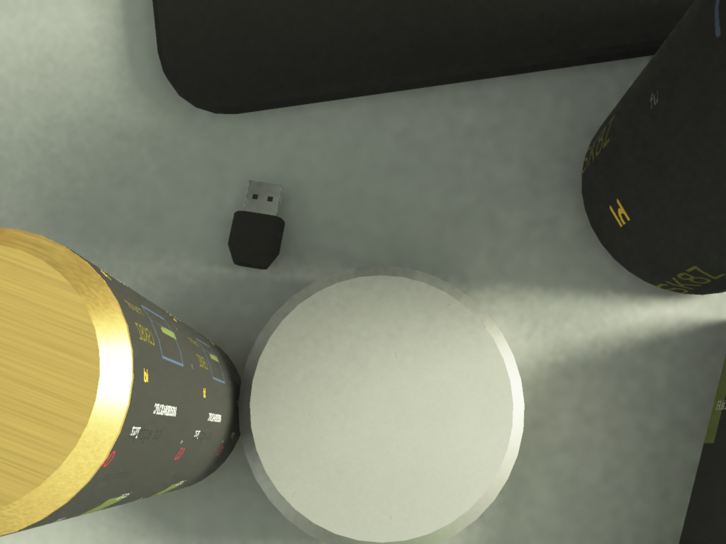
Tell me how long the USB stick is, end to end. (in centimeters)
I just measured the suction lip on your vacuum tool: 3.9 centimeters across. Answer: 3.1 centimeters.
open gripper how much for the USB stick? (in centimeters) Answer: 1.8 centimeters.
